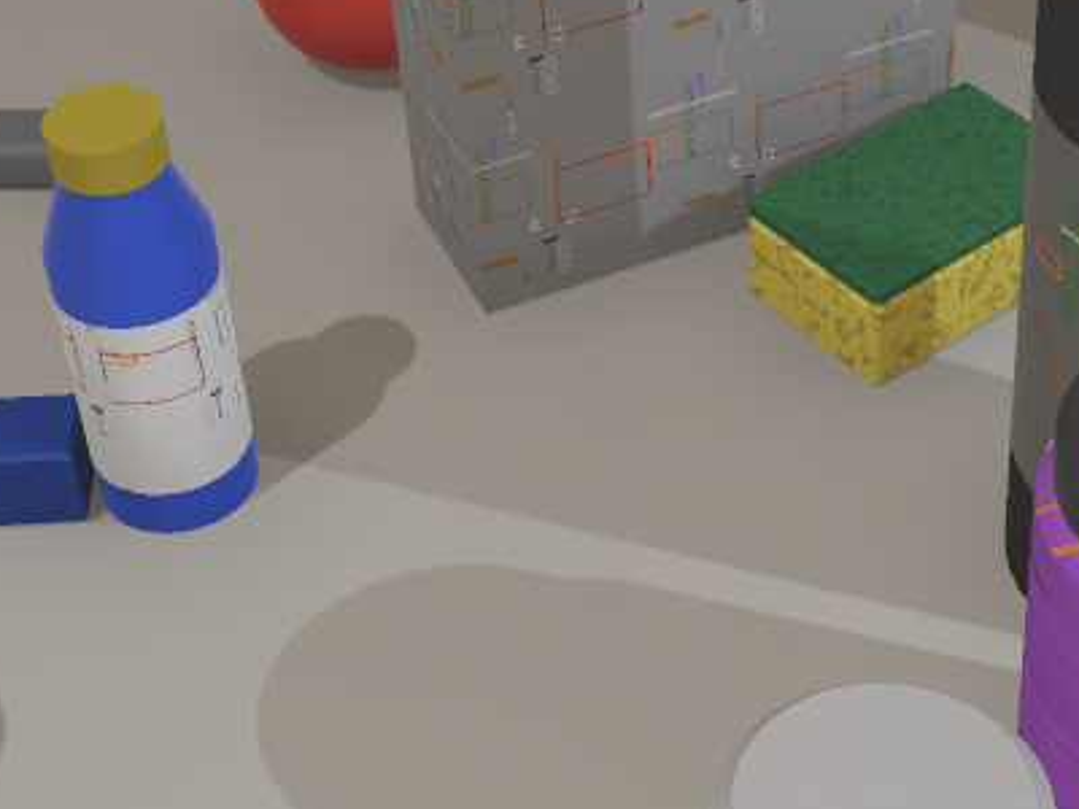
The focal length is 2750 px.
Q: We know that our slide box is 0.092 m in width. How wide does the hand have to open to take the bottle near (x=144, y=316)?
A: 0.043 m.
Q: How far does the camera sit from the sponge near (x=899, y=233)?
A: 0.785 m.
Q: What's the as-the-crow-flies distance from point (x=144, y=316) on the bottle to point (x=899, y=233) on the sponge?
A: 0.217 m.
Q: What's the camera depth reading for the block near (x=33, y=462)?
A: 0.743 m.
